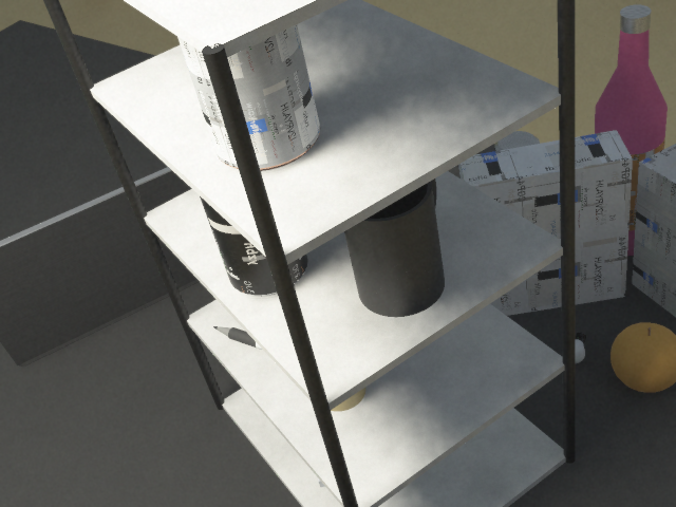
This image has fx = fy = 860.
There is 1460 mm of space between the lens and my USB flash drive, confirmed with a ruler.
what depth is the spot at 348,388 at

595 mm.

